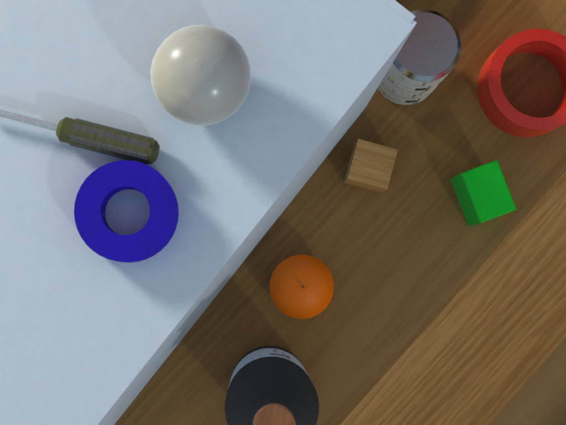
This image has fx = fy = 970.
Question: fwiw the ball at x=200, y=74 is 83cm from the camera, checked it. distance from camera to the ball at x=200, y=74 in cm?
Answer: 83 cm

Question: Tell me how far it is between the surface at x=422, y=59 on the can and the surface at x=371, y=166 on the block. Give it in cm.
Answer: 17.3 cm

